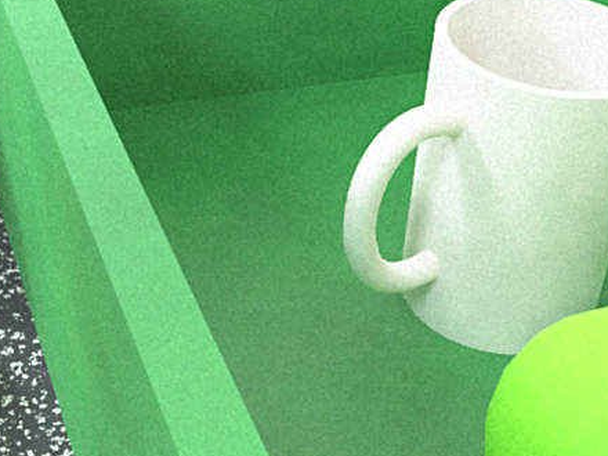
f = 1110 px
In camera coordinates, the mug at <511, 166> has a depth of 0.326m.
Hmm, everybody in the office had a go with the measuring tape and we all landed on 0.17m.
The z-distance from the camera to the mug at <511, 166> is 0.17m.
